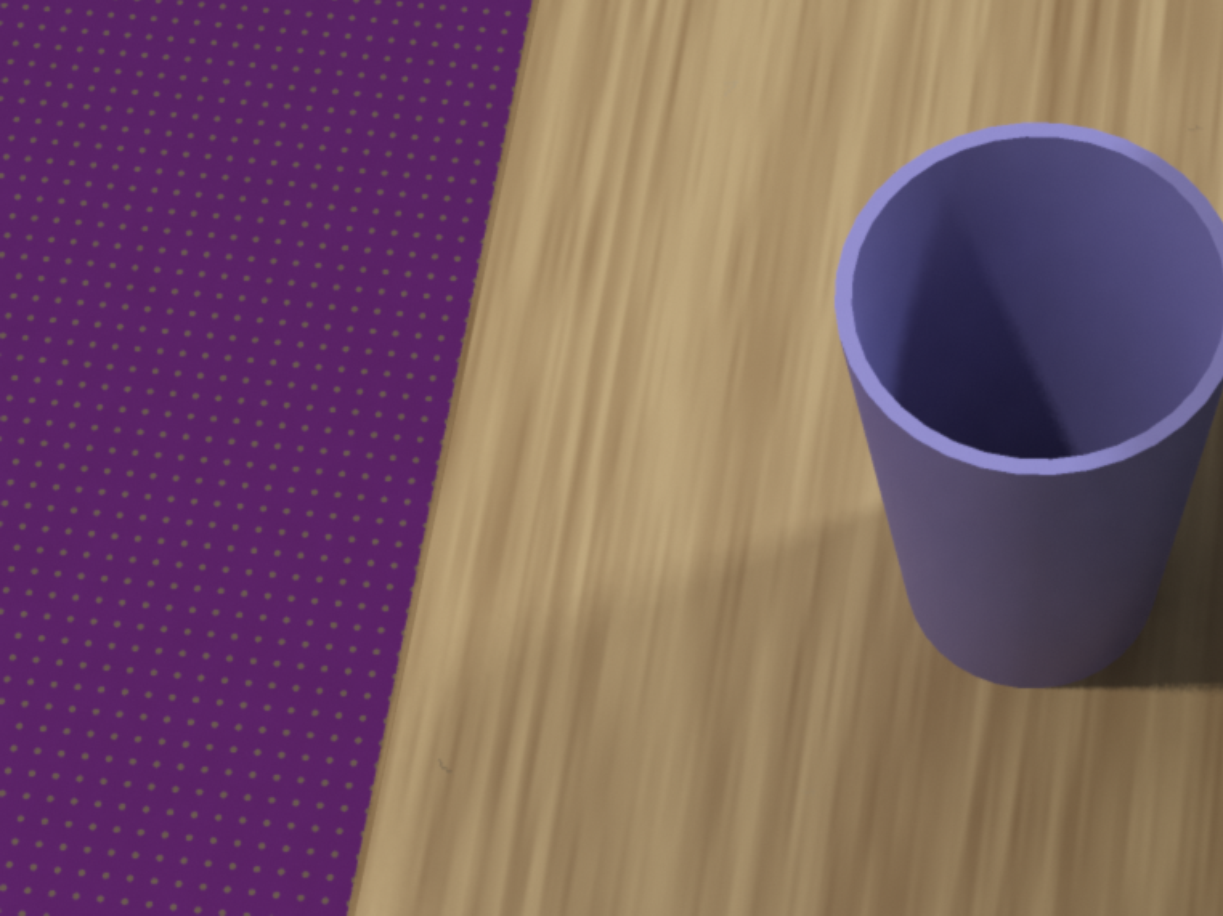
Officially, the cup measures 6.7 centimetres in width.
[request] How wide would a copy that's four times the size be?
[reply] 26.8 centimetres
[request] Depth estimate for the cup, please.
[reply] 75.1 centimetres
